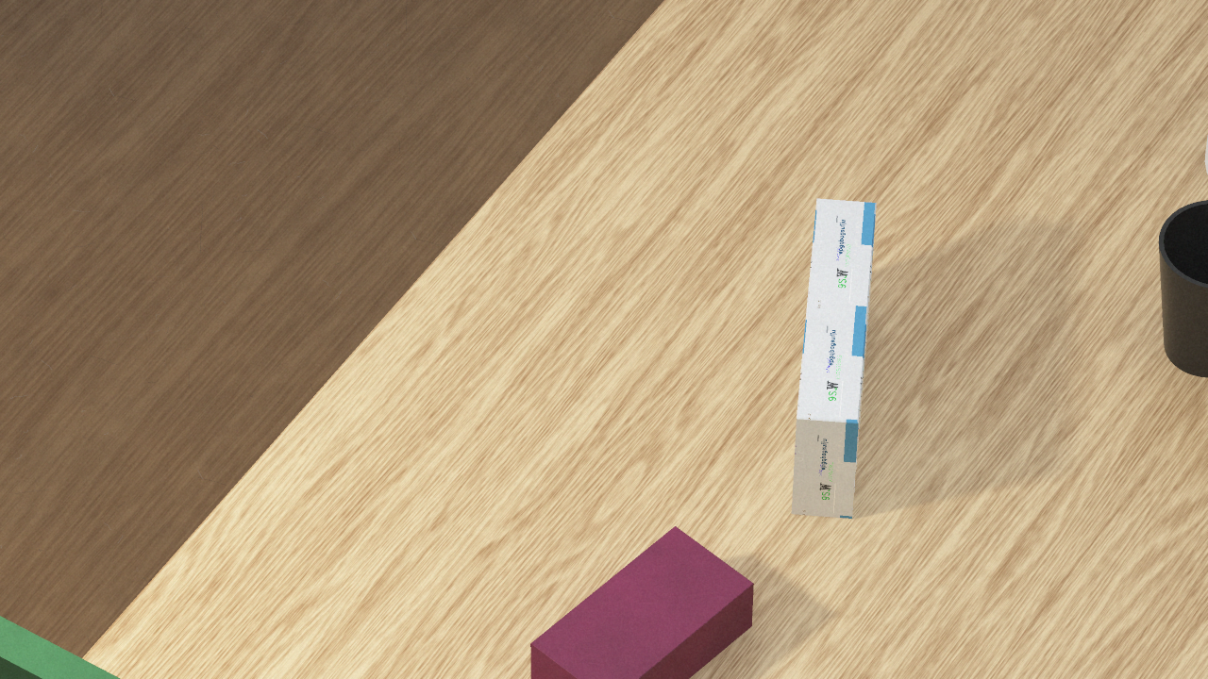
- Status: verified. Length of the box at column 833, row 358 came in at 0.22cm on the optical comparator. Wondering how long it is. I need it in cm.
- 0.22cm can't be right. It looks like about 19cm.
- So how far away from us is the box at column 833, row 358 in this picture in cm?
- 316cm
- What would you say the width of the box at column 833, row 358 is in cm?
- 4cm
